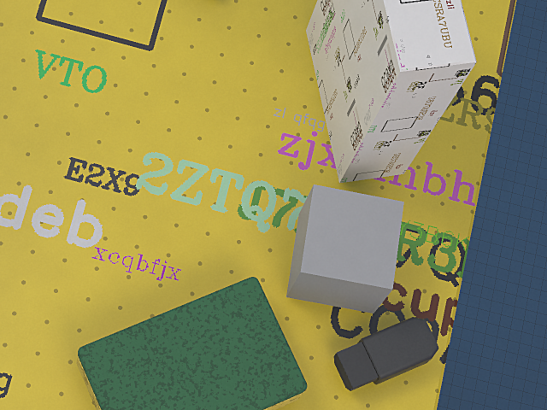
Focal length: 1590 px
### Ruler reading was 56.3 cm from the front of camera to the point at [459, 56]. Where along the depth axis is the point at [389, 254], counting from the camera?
62.3 cm.

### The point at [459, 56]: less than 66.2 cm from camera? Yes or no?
Yes.

